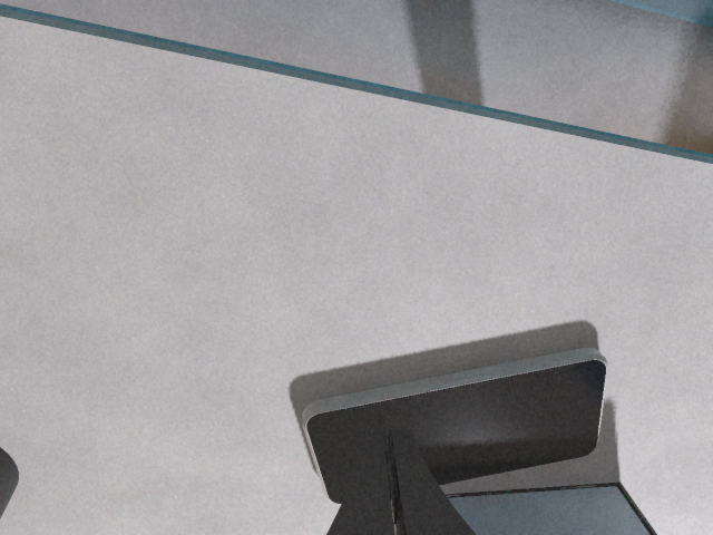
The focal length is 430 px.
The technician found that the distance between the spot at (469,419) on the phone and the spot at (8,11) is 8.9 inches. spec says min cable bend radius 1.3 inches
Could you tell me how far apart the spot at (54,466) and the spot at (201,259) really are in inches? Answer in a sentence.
I get 5.3 inches.
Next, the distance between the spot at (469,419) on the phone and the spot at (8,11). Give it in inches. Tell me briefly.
8.9 inches
